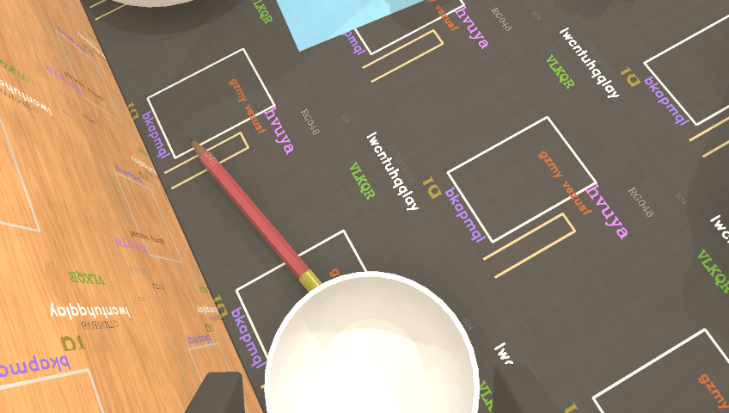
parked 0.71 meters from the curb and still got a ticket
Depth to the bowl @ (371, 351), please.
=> 0.266 meters.
